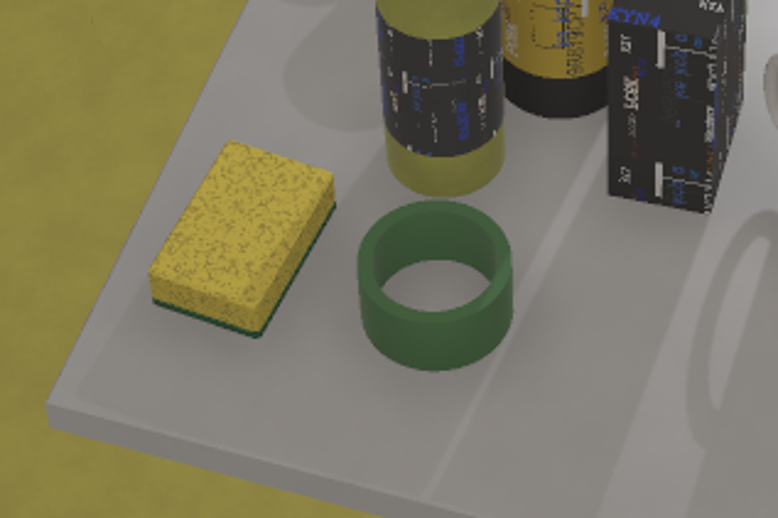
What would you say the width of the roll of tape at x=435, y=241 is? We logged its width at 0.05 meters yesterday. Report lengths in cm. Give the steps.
True size ~ 5.0 cm, as given
Answer: 5.0 cm
